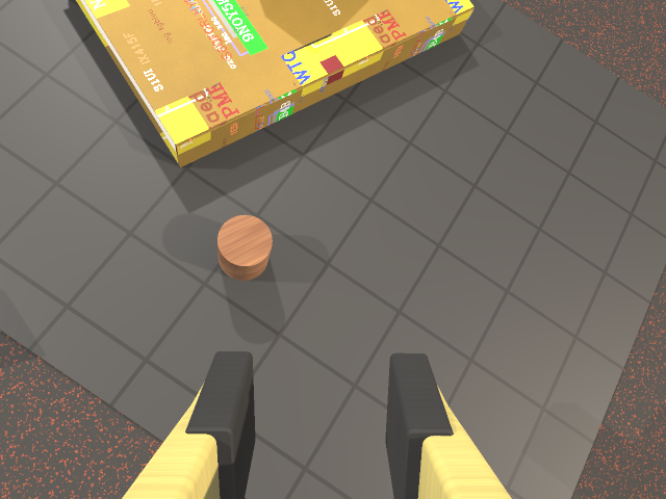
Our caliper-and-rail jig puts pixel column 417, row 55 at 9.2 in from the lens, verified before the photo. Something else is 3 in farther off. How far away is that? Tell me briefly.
Going by the figure you gave, it's 12.2 in.
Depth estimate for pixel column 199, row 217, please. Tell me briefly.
The depth is 7.7 in.
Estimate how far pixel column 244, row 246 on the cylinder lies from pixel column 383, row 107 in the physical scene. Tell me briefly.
I get 3.5 in.
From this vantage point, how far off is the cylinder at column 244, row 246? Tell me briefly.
It's 6.9 in away.
